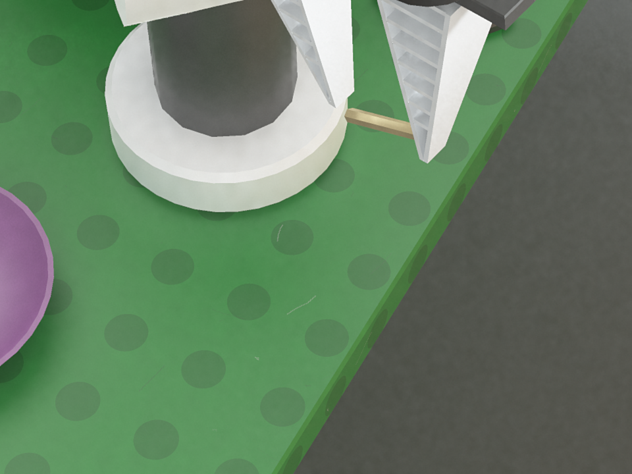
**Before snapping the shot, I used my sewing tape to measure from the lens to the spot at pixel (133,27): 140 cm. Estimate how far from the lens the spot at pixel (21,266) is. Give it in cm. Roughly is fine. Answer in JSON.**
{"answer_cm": 128}

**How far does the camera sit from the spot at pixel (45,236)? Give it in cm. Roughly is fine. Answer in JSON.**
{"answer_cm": 127}

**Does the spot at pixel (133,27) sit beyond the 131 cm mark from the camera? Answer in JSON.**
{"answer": true}

